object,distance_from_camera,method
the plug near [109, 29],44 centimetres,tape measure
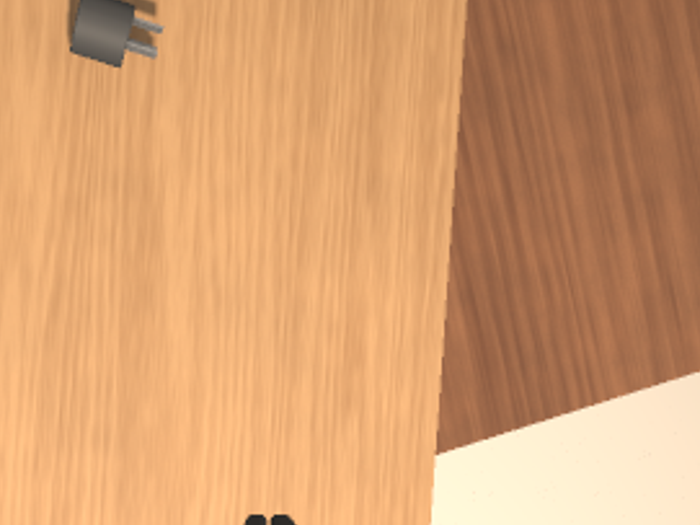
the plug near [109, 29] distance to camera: 44 centimetres
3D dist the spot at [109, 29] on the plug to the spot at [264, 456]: 28.4 centimetres
